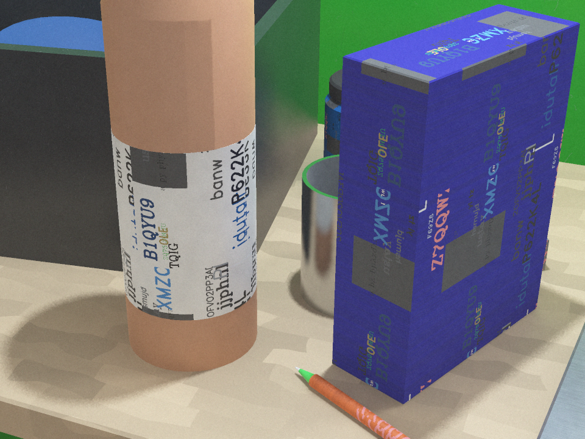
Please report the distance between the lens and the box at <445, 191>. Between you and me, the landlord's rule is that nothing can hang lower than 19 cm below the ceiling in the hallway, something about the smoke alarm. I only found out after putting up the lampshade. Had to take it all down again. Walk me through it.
Actual size ≈ 24.3 cm
Edge pixels: (406, 402), (465, 15)
Apparent size = √((465 − 406)² + (402 − 15)²) = 391 px
Focal length ≈ 960 px
Depth = focal length × actual size ÷ apparent size = 960 × 24.3 ÷ 391 = 59.7 cm
